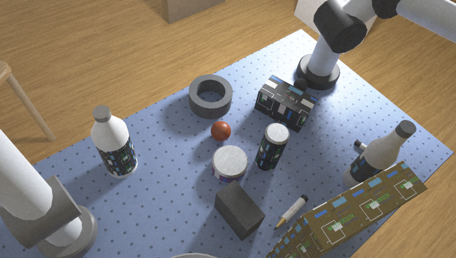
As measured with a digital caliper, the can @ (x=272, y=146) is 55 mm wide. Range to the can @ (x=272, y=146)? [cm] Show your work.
Actual span = 5.5 cm (as stated)
Endpoints: (261, 142), (282, 152)
Span in the image = sqrt((282 - 261)**2 + (152 - 142)**2) = 23 px
Focal length ~ 320 px
Distance = focal length * actual span / span in the image = 320 * 5.5 / 23 = 76.5 cm
